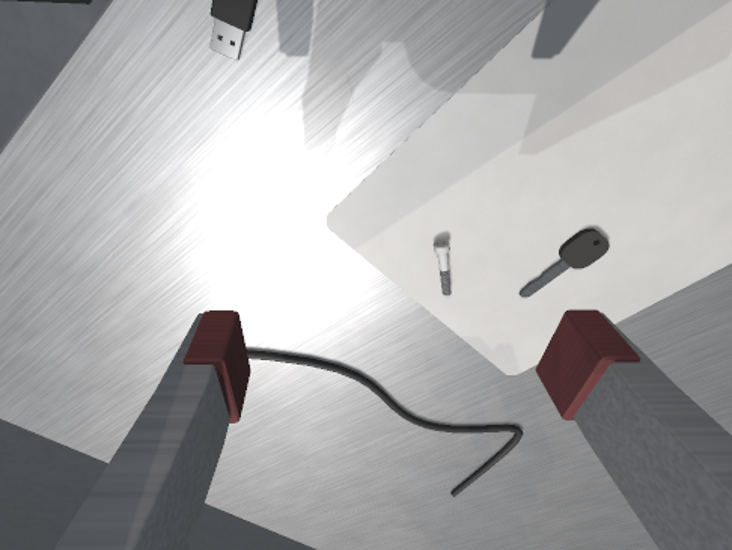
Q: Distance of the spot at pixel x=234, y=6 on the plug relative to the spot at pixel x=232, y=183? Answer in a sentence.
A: It's about 0.08 m.
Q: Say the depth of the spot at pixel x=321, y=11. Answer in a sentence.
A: I'd estimate 0.14 m.
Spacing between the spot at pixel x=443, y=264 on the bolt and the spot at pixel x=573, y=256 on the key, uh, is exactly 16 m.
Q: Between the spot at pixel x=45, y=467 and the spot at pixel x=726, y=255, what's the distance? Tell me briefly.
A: Roughly 2.897 m in a straight line.
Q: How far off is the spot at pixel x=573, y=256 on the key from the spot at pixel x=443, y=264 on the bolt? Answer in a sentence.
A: 16 m can't be right. It looks like about 0.08 m.
